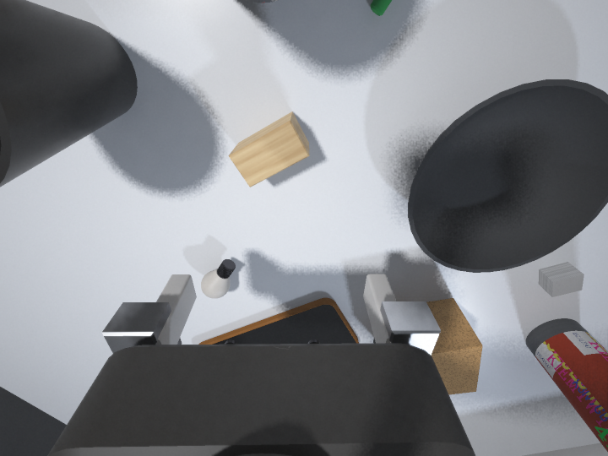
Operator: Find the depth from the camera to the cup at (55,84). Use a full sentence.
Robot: The cup at (55,84) has a depth from the camera of 109 mm.
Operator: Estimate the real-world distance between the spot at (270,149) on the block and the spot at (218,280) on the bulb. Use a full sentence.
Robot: The straight-line distance between the spot at (270,149) on the block and the spot at (218,280) on the bulb is 123 mm.
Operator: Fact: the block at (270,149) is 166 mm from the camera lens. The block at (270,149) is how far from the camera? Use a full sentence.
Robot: In camera coordinates, the block at (270,149) has a depth of 166 mm.
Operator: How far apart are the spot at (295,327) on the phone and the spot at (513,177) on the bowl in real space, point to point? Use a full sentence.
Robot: Taking depth into account, the spot at (295,327) on the phone and the spot at (513,177) on the bowl are 219 mm apart.
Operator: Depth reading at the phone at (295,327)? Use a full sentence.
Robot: Measured from the camera, the phone at (295,327) is 279 mm away.
